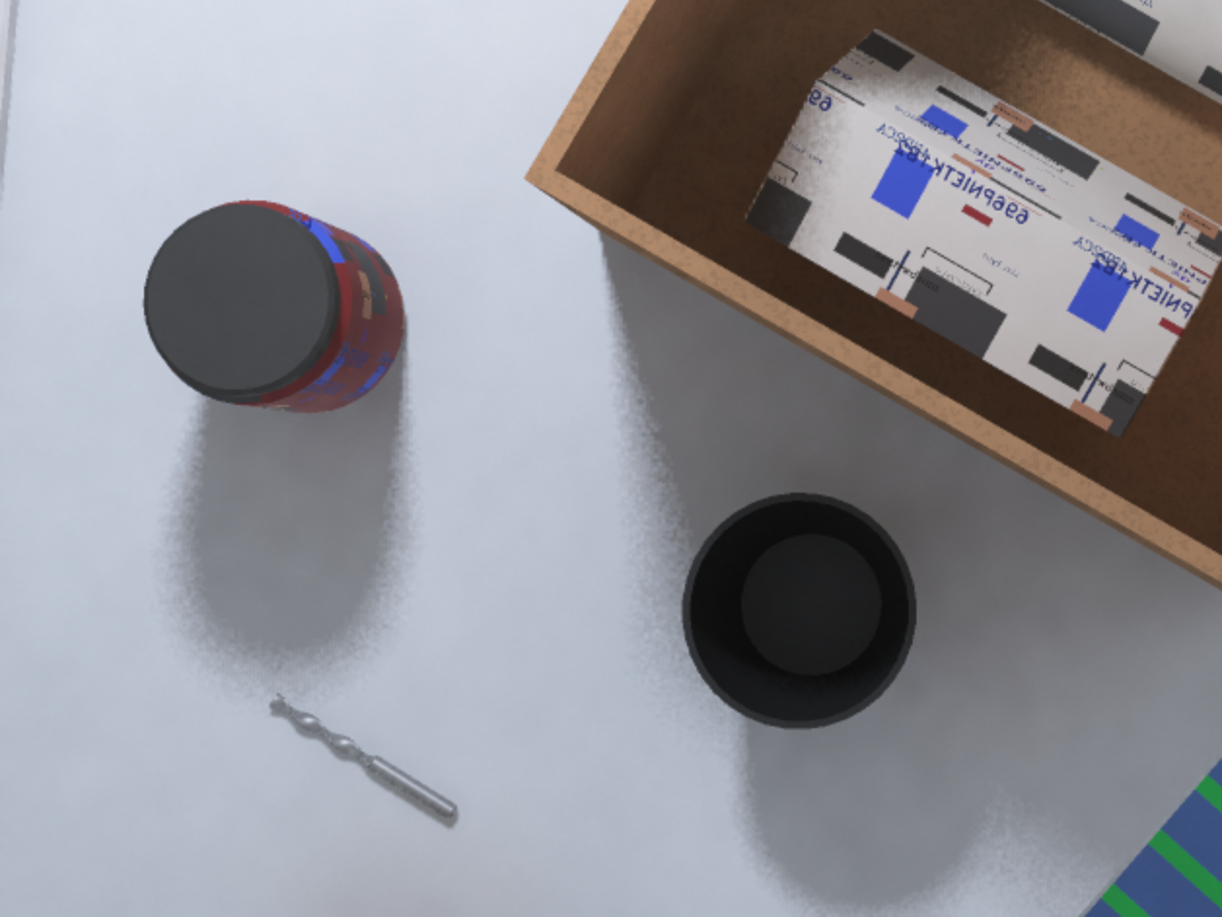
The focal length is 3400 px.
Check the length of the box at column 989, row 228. Approx. 0.17 metres
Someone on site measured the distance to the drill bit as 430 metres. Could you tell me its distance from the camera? Roughly 1.37 metres. The 430 metres figure must have the wrong number or unit.
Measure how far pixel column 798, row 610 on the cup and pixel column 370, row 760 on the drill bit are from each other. Approx. 0.18 metres
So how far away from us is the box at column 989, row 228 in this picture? Approx. 1.29 metres
